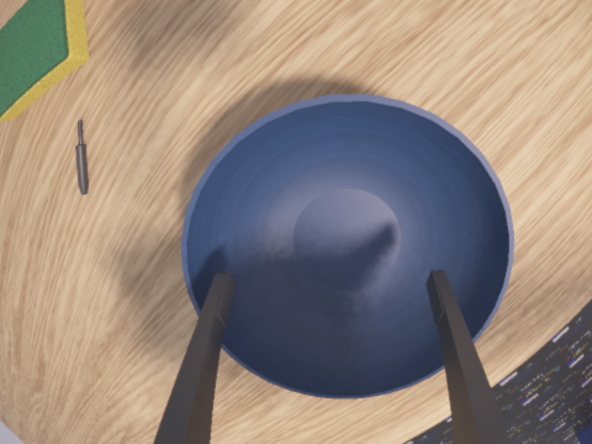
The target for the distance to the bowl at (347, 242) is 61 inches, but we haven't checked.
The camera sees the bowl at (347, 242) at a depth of 7 inches.
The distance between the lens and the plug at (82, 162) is 7 inches.
